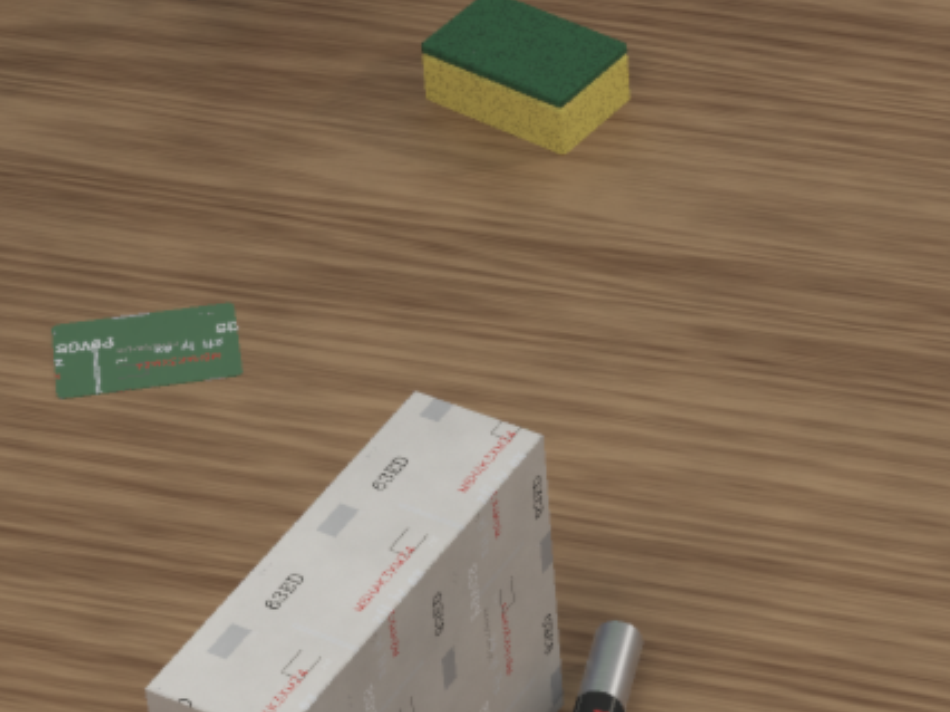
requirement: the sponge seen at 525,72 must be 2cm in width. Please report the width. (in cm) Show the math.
Depth: about 207.7 cm
Edge pixels: (502, 128), (547, 14)
Size in the image = sqrt((547 - 502)^2 + (128 - 14)^2) = 123 px
Focal length: about 4210 px
Actual size = depth * size in the image / focal length = 207.7 * 123 / 4210 = 6.1 cm
